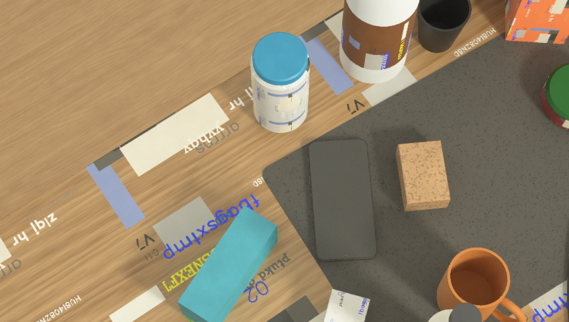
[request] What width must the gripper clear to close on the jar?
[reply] 7 cm
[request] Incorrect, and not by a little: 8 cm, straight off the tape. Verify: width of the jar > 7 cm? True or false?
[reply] True
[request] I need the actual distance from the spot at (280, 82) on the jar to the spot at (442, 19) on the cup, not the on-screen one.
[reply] 36 cm
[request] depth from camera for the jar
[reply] 143 cm
